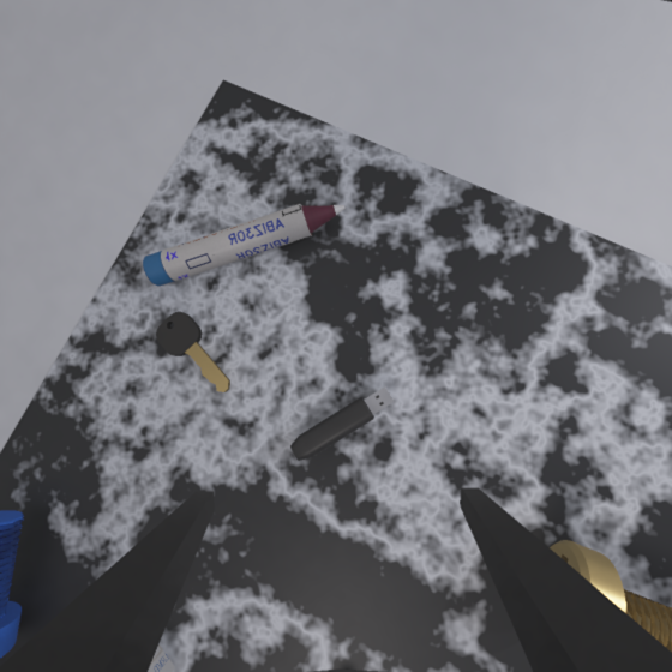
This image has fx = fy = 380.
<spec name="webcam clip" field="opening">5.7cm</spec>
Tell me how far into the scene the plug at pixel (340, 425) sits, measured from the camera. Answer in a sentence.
The range from the camera to the plug at pixel (340, 425) is 17.2cm.
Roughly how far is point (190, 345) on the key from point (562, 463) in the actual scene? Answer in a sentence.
Between point (190, 345) on the key and point (562, 463), the distance is 18.7cm.
